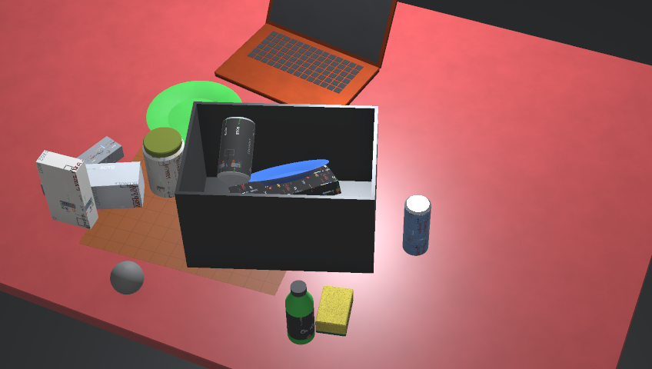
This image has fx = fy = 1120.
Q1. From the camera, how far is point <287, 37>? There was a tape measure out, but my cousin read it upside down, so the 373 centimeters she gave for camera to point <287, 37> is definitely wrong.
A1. 276 centimeters.

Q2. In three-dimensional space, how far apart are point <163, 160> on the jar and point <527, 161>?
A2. 80 centimeters.

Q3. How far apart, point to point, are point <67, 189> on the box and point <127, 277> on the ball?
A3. 24 centimeters.

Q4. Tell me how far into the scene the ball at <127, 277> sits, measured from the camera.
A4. 219 centimeters.

